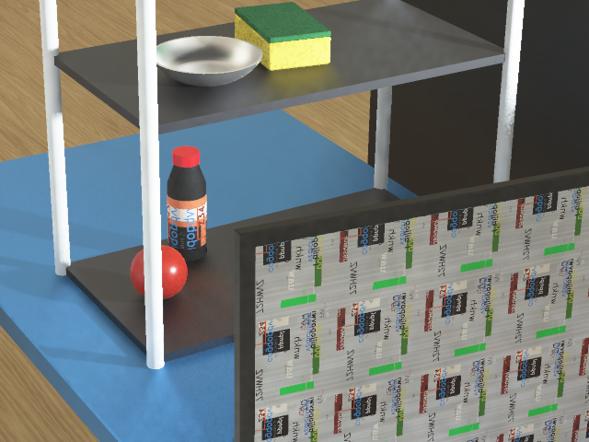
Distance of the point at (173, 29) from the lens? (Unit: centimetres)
about 510.3 cm
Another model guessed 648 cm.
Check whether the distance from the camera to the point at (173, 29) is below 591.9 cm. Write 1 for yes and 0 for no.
1
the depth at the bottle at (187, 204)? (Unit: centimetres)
about 169.3 cm
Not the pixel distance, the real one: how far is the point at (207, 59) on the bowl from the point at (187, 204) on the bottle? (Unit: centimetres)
about 19.2 cm
